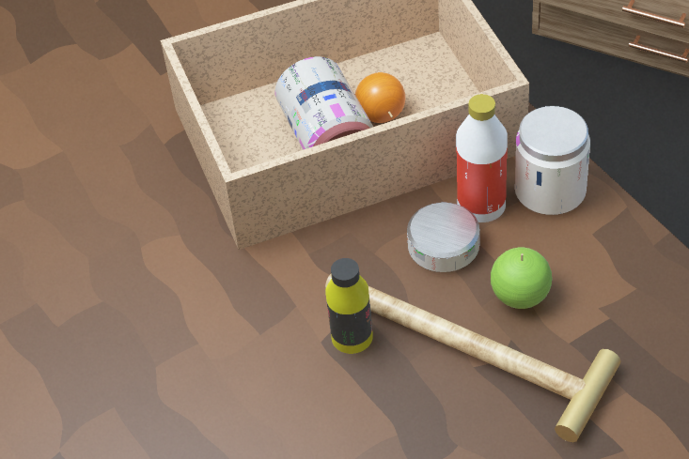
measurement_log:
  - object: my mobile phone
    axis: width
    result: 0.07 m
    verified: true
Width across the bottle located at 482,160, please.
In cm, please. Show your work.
Depth ≈ 165.1 cm
Edge pixels: (457, 158), (506, 158)
Size in pixels = 506 - 457 = 49 px
Focal length ≈ 1430 px
Physical size = depth * size in pixels / focal length = 165.1 * 49 / 1430 = 5.7 cm
